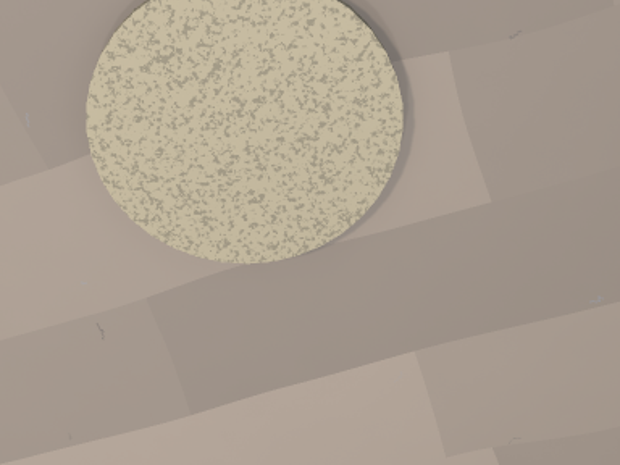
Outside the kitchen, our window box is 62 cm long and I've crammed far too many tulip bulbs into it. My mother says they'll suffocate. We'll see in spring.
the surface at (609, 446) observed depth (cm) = 32.6
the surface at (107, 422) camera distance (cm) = 30.9
